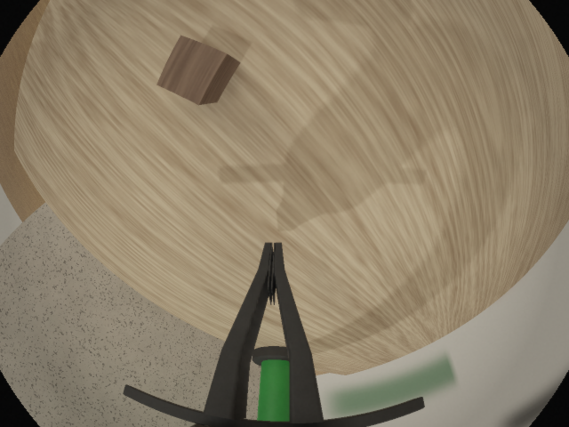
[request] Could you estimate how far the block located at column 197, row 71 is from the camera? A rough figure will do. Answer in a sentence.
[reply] The depth of the block located at column 197, row 71 is 7 cm.
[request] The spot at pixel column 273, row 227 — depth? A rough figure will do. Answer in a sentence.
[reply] The spot at pixel column 273, row 227 has a depth from the camera of 15 cm.
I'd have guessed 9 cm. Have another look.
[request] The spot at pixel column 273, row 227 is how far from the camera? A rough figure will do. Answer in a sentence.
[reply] The distance from the camera to the spot at pixel column 273, row 227 is 15 cm.
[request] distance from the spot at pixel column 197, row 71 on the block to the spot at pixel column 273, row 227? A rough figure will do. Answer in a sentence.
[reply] The segment joining the spot at pixel column 197, row 71 on the block and the spot at pixel column 273, row 227 has a length of 11 cm.
